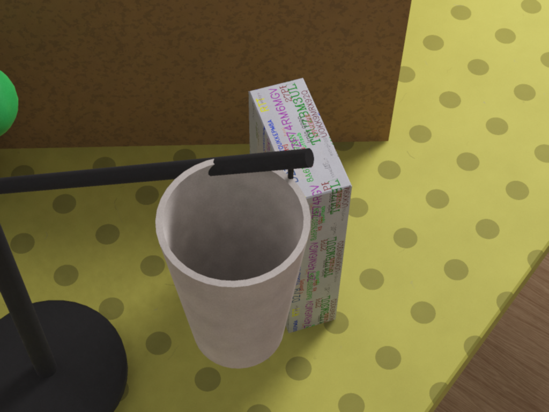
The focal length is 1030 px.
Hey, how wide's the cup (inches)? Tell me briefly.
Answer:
About 2.5 inches.
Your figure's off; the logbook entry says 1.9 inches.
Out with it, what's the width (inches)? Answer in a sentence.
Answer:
That's given as 1.9 inches.
